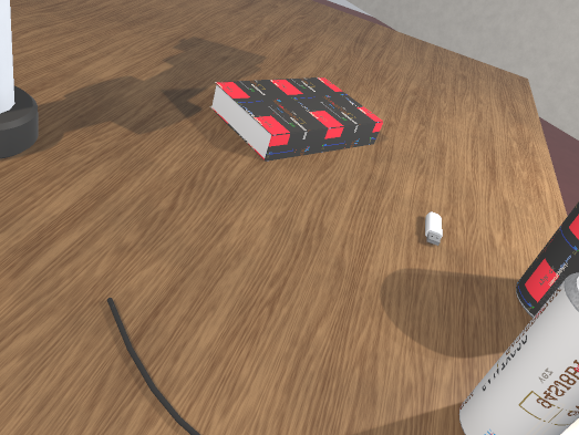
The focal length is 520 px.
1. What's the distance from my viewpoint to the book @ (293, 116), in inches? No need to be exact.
About 24 inches from the camera.
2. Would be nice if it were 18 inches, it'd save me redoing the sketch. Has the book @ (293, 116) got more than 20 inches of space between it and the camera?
Yes
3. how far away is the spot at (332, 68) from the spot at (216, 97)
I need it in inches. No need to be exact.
approx 12 inches
